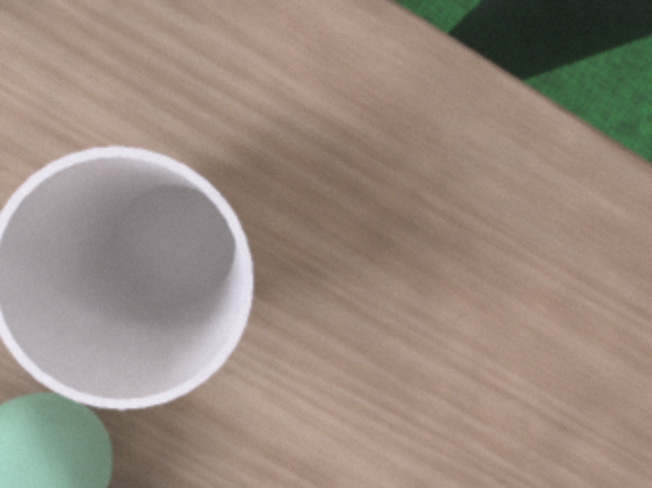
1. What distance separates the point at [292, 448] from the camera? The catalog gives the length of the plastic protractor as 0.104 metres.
0.355 metres
